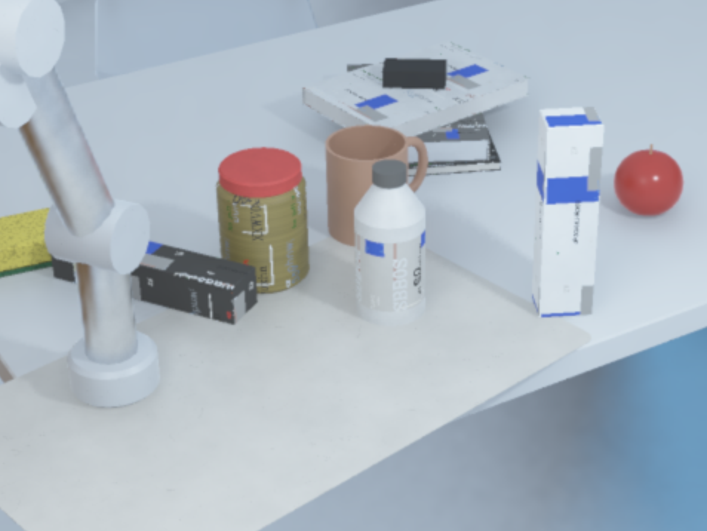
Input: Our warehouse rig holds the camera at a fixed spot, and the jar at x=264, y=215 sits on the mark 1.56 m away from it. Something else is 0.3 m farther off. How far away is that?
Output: 1.86 m
